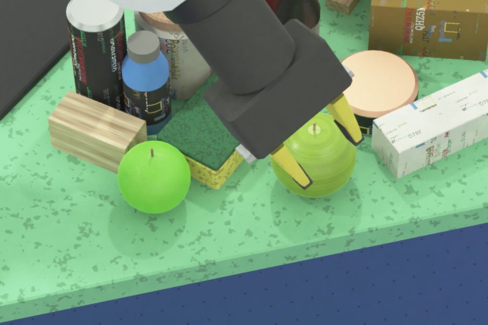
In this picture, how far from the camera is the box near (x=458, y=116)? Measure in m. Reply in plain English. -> Roughly 1.71 m from the viewpoint.
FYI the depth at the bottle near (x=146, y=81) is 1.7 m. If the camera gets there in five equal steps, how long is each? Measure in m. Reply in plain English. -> It works out to 0.34 m.
